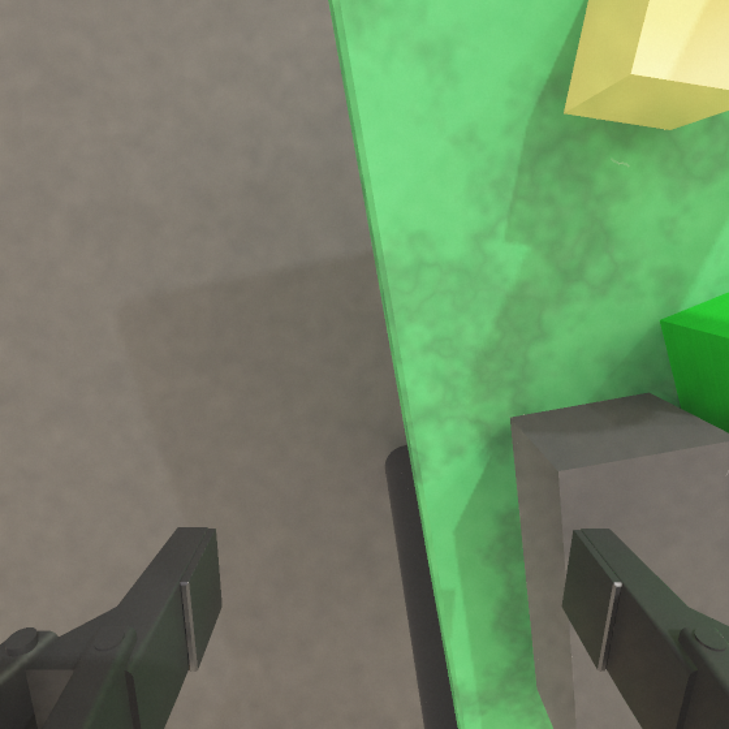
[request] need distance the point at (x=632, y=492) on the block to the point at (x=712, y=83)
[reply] ~10.5cm
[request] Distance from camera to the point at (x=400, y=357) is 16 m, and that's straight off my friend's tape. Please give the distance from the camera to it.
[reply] Roughly 15.8cm. The 16 m figure must have the wrong number or unit.
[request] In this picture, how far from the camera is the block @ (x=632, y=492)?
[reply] ~12.9cm
